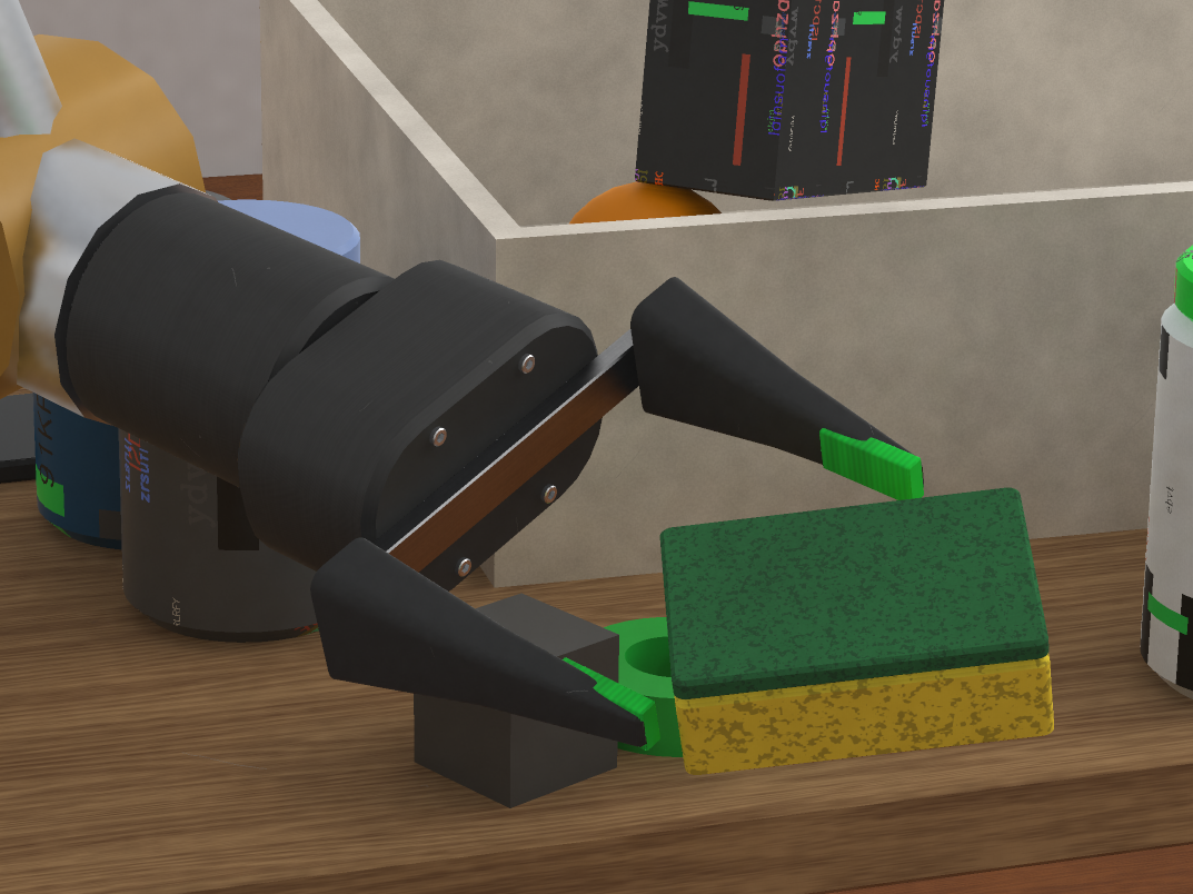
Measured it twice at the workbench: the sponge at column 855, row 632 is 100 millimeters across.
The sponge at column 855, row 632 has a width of 100 millimeters.
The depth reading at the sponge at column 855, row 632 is 1034 millimeters.
